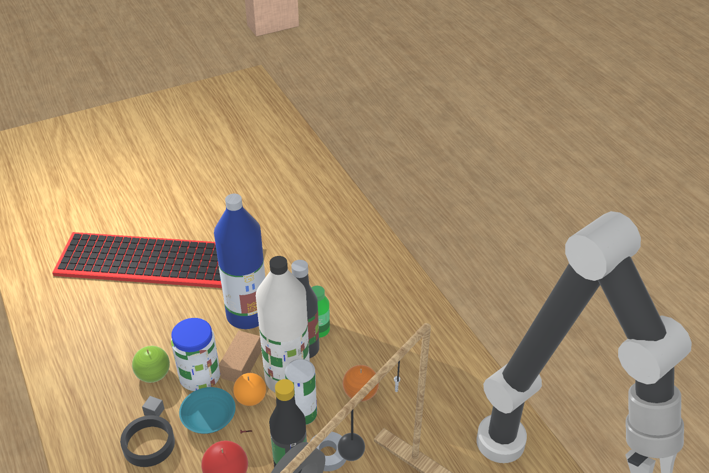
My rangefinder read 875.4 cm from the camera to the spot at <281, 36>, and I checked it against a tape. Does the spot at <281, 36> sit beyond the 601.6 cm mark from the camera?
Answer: yep
